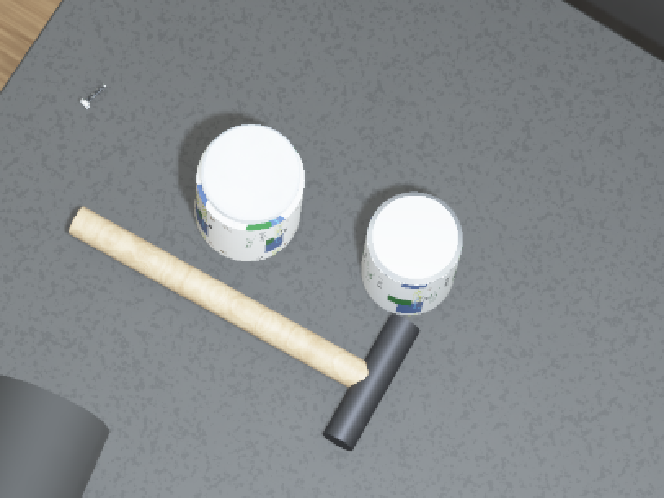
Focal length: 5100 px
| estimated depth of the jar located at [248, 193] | 3.92 meters |
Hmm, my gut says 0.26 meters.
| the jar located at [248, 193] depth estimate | 3.92 meters |
